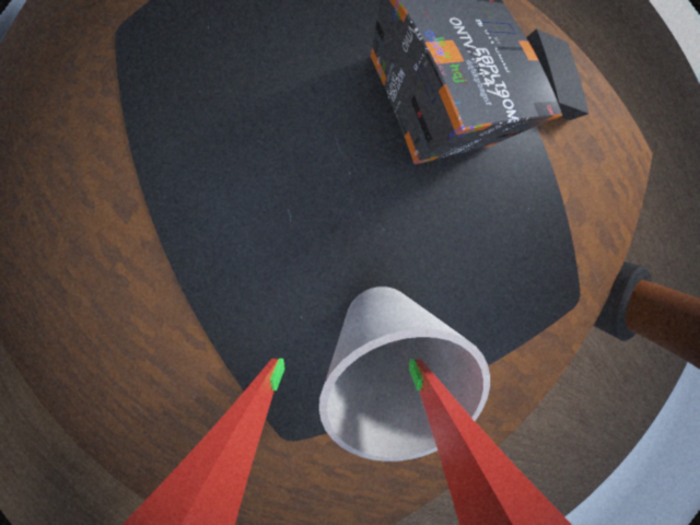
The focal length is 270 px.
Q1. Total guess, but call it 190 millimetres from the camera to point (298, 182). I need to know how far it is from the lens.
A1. around 169 millimetres

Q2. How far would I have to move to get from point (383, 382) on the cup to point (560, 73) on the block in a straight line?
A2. around 275 millimetres

